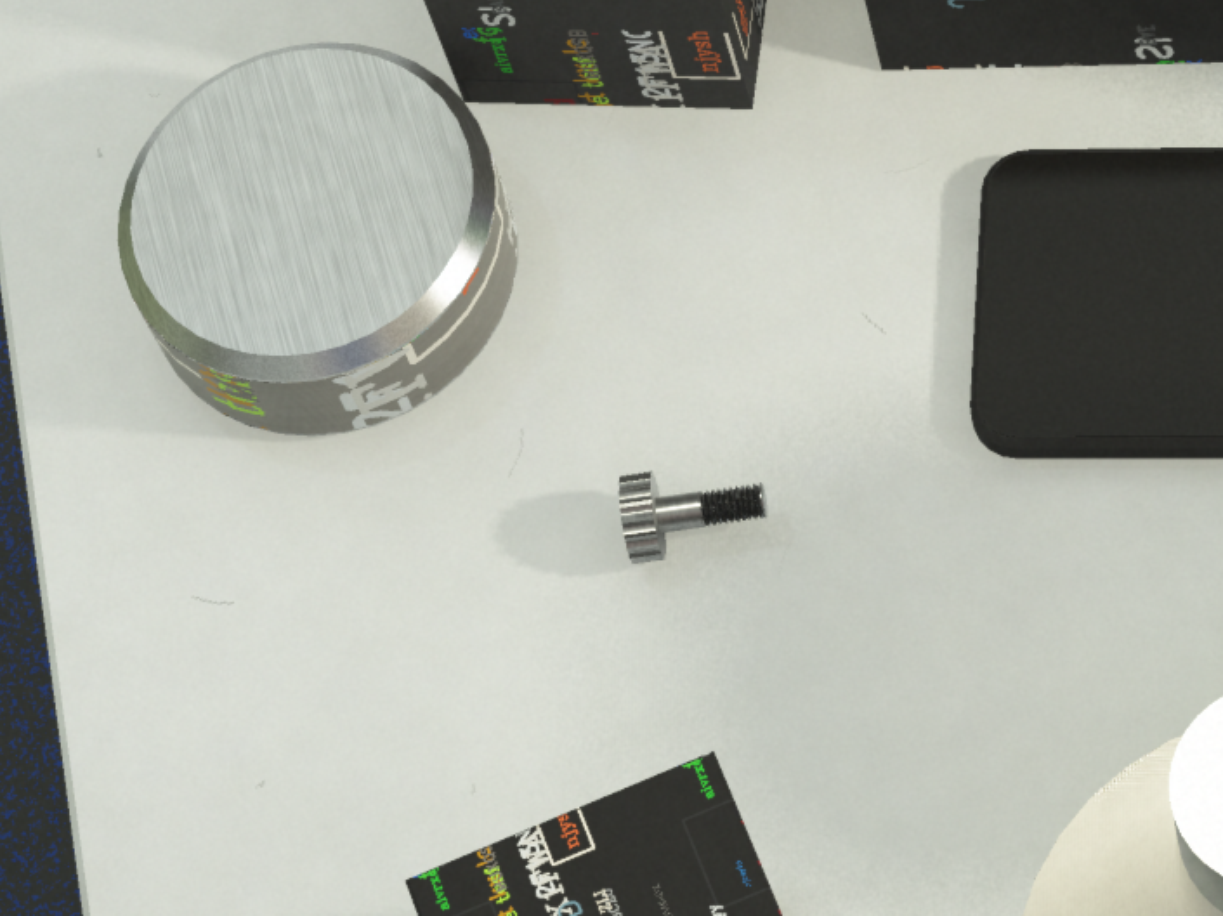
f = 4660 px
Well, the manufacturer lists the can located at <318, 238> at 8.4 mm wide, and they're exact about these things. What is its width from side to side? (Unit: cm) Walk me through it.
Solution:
8.4 mm can't be right, so I'll go by the picture.
Depth ≈ 101.7 cm
Edges: (141, 313), (494, 166)
Apparent size = √((494 - 141)² + (313 - 166)²) = 382 px
True size = depth · apparent size / focal length = 101.7 · 382 / 4660 = 8.3 cm
